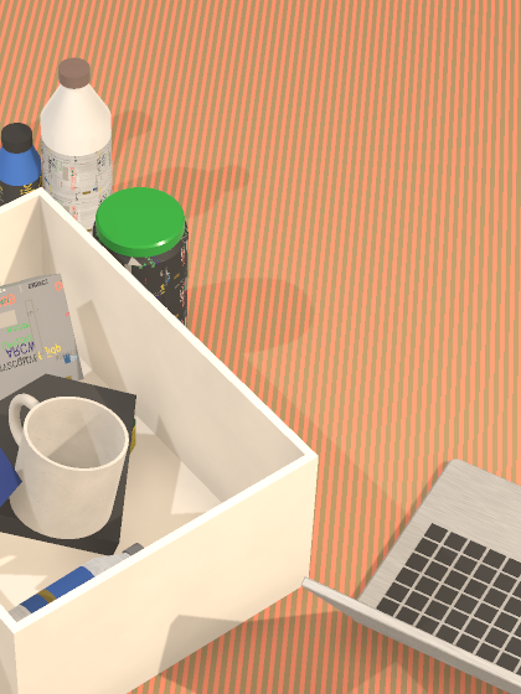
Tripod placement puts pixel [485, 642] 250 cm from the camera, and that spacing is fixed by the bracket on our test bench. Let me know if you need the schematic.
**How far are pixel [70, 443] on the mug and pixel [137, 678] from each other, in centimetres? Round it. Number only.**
27

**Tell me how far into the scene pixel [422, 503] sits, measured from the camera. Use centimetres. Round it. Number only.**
263

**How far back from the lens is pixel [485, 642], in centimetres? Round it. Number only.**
250

